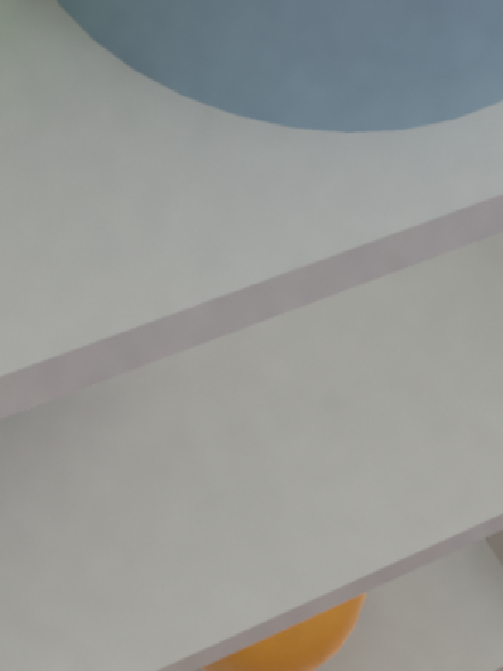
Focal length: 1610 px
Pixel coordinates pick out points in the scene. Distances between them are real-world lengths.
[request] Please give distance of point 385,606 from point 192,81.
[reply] Straight-line distance, point 385,606 to point 192,81: 30.8 centimeters.
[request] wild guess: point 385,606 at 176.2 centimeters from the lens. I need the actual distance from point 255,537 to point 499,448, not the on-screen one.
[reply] The 3D distance between point 255,537 and point 499,448 comes to 6.4 centimeters.
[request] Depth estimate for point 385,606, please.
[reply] In camera coordinates, point 385,606 has a depth of 51.4 centimeters.
